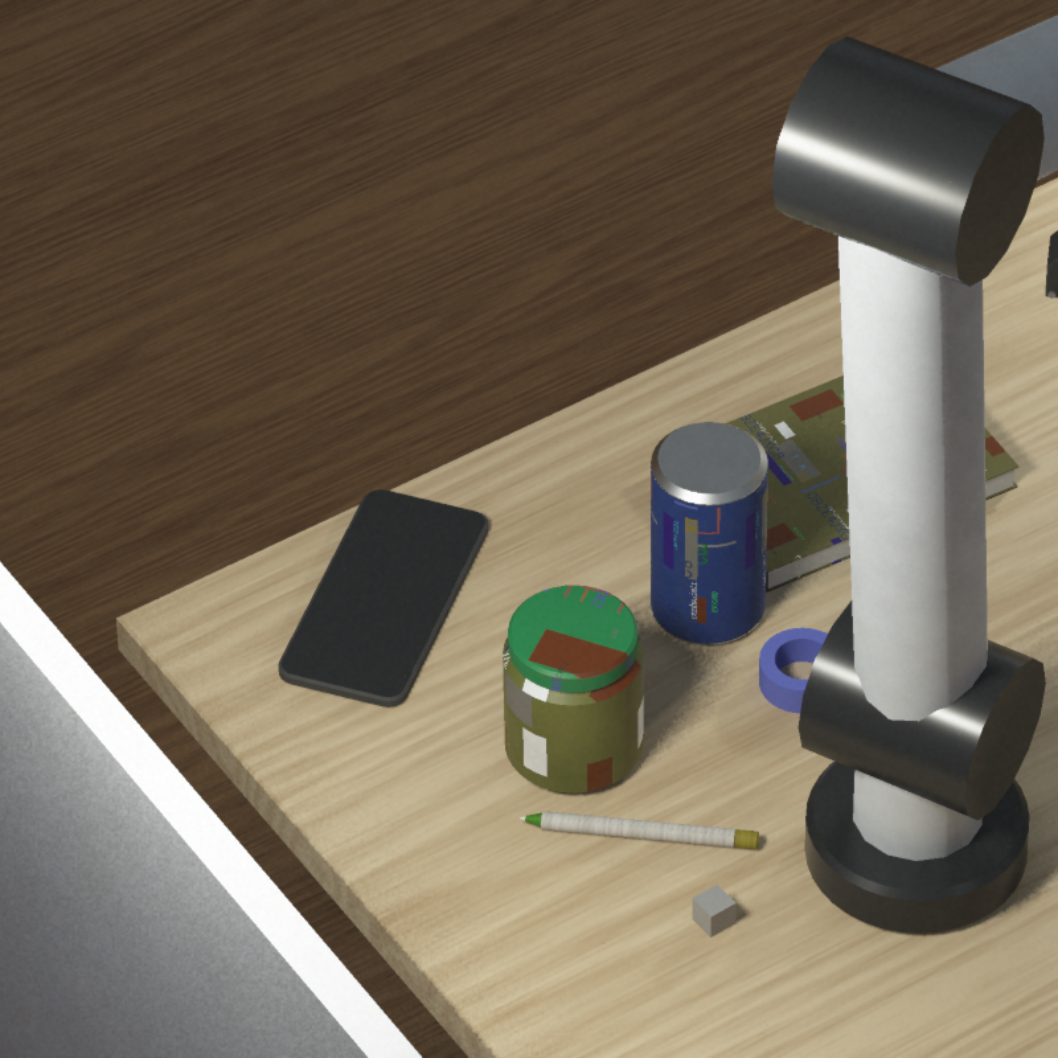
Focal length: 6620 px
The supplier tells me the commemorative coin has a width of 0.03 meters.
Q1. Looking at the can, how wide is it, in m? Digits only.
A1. 0.07

